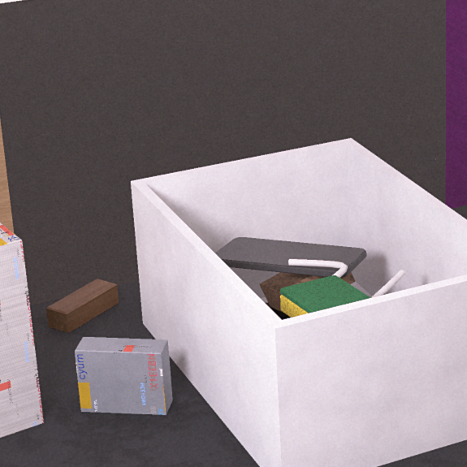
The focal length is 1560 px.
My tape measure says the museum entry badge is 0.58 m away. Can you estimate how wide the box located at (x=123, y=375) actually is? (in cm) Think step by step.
Distance: about 152.2 cm
Opposite edges: (77, 374), (170, 377)
Apparent size = sqrt((170 - 77)^2 + (377 - 374)^2) = 93 px
Actual size = distance * apparent size / focal length = 152.2 * 93 / 1560 = 9.1 cm
